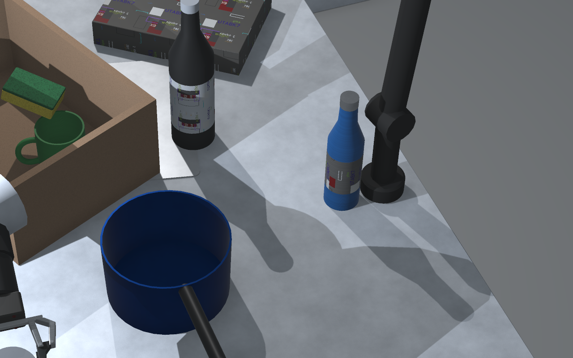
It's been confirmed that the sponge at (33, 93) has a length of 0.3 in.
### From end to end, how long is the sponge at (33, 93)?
It looks closer to 0.3 ft, so I'd double-check that 0.3 in.

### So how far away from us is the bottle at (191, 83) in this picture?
Roughly 7.5 ft.

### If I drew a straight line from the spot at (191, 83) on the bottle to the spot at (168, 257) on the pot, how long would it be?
Roughly 1 ft.

